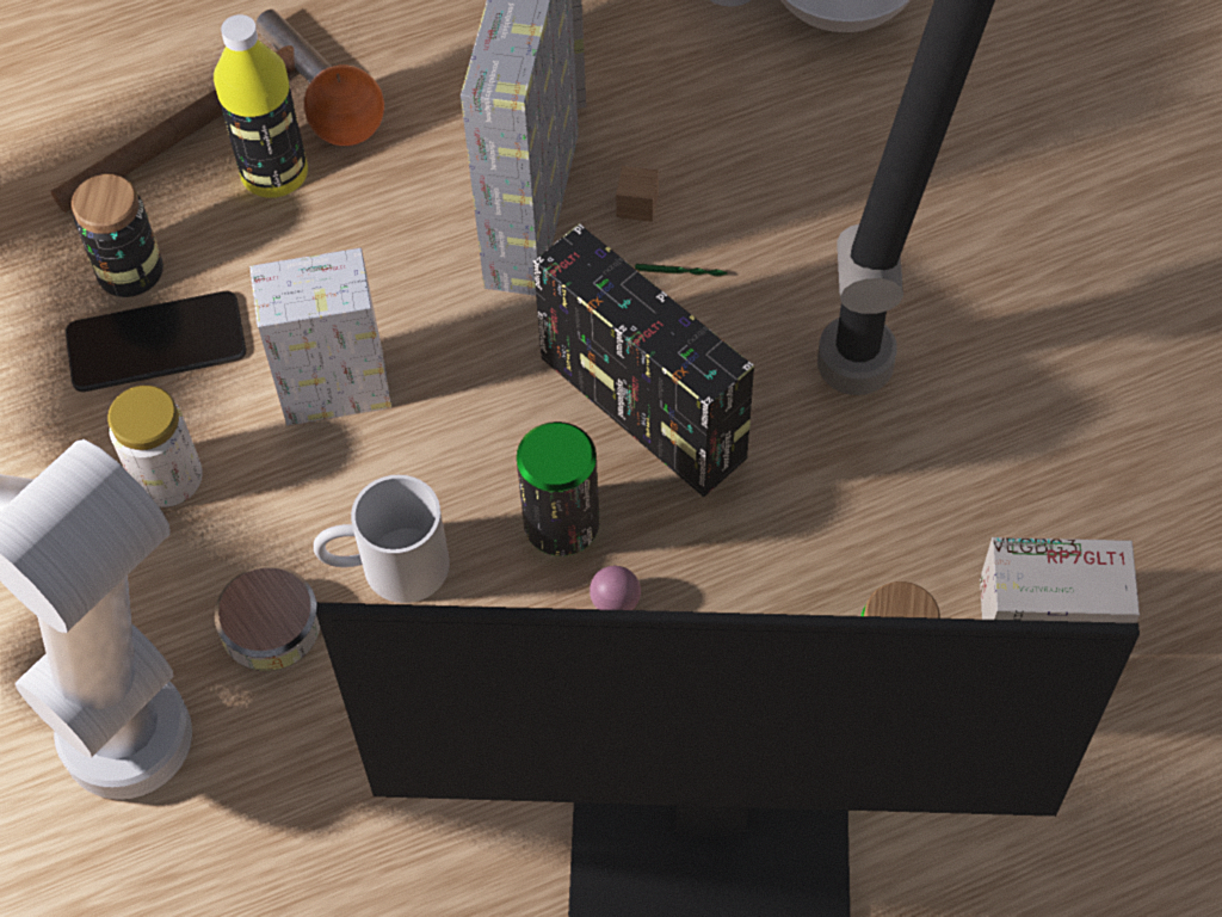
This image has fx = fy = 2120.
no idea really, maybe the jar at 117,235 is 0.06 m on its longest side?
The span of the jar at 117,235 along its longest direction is 0.12 m.
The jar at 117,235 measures 0.06 m across.
